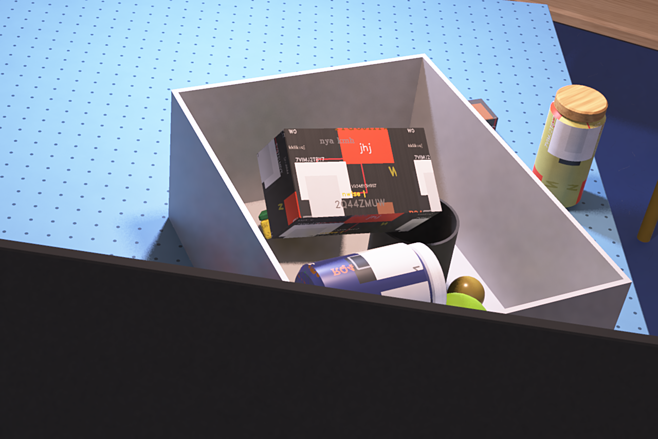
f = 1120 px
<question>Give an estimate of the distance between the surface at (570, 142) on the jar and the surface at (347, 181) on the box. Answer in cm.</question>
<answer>36.2 centimeters</answer>
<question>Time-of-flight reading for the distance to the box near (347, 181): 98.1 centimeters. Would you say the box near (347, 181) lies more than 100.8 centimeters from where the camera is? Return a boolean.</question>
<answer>False</answer>
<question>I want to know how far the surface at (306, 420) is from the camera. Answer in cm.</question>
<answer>56.7 centimeters</answer>
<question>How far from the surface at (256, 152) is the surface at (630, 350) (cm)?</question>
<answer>70.6 centimeters</answer>
